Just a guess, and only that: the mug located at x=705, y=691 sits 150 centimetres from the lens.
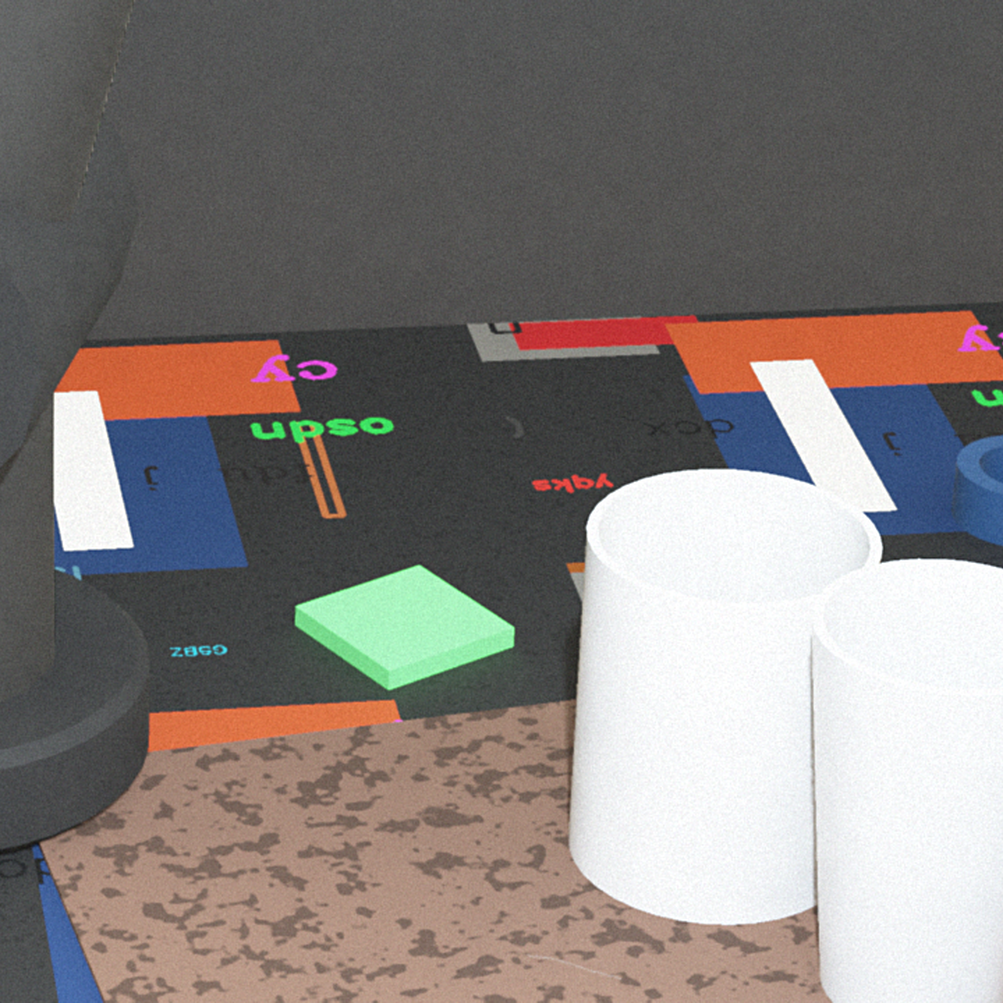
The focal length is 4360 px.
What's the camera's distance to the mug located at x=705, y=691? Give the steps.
Physical size ~ 13.1 cm
Endpoints: (665, 915), (746, 473)
Size in the image = sqrt((746 - 665)**2 + (915 - 473)**2) = 449 px
Depth = focal length * physical size / size in the image = 4360 * 13.1 / 449 = 127.2 cm
